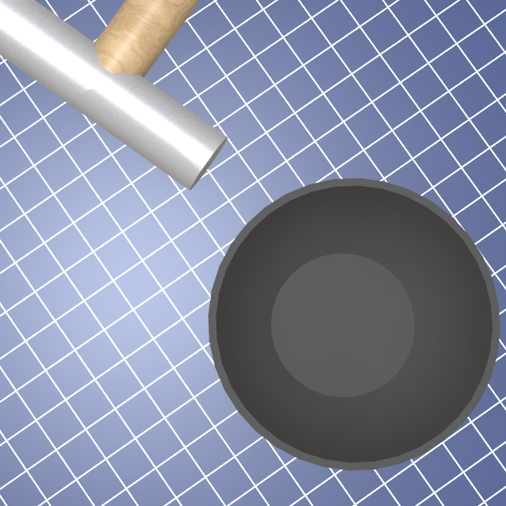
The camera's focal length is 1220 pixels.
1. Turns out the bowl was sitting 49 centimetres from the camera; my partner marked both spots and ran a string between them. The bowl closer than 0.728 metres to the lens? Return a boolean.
True
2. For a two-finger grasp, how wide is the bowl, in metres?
The span of the bowl from edge to edge is 0.11 metres.
